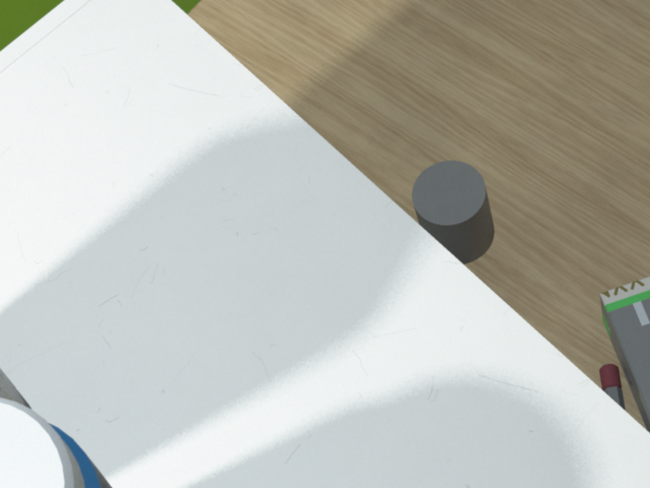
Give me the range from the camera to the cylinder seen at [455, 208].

Its depth is about 86.5 centimeters.

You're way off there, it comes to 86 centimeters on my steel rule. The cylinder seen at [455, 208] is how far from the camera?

Depth: 86 centimeters.

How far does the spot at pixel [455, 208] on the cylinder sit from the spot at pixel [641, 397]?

12.3 centimeters

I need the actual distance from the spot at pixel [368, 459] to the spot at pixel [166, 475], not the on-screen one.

Straight line: 6.7 centimeters.

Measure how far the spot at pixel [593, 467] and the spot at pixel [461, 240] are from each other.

Straight line: 29.6 centimeters.

